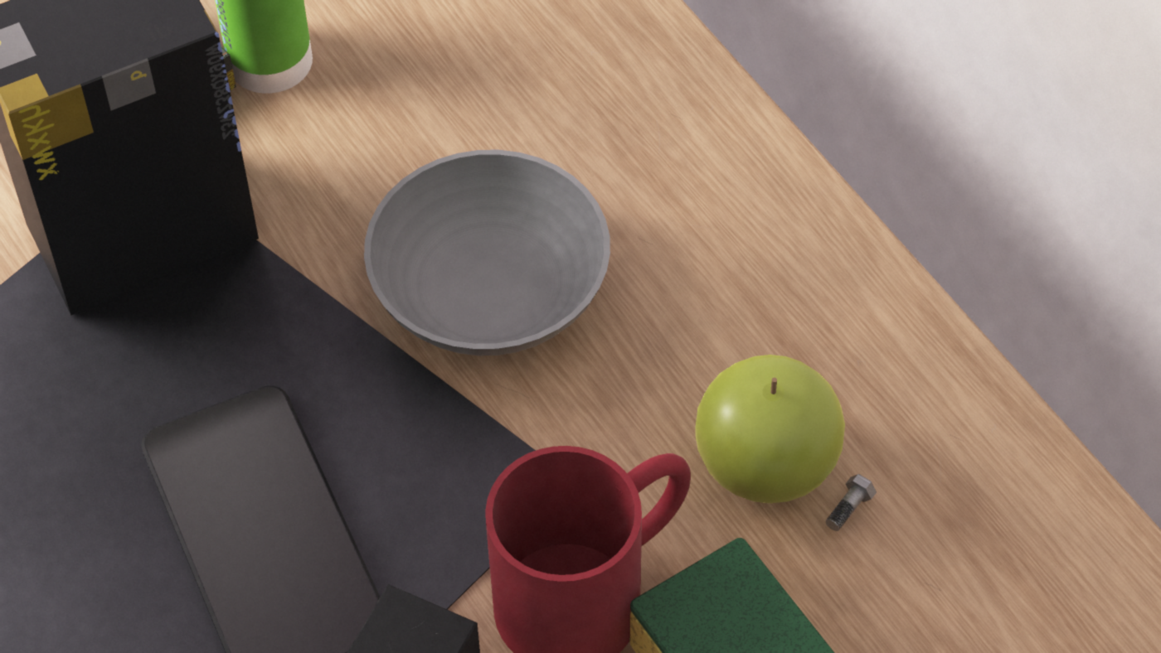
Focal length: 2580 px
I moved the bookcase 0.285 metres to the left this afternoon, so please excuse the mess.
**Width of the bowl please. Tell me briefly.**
About 0.119 metres across.

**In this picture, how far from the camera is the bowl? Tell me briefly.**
Depth: 1.282 metres.

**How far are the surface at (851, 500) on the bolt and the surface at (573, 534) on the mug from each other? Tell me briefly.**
0.13 metres or so.

